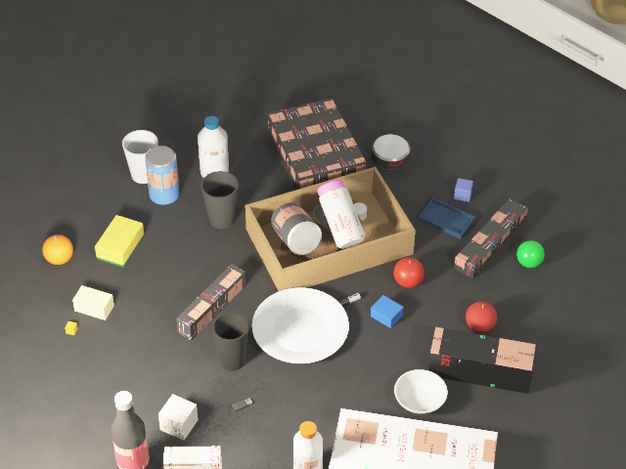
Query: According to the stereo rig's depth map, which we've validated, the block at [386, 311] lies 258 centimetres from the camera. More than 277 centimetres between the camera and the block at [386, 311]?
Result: no
